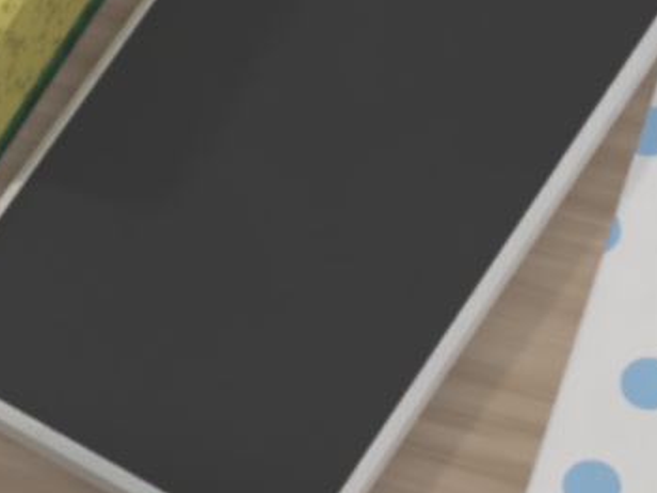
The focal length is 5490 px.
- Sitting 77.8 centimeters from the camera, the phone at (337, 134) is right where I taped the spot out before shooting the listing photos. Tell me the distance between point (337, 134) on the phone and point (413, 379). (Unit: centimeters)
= 4
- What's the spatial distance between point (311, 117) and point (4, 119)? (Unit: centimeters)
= 4.3
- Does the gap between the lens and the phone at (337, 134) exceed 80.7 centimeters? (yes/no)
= No
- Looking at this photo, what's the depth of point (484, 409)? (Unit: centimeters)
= 76.7
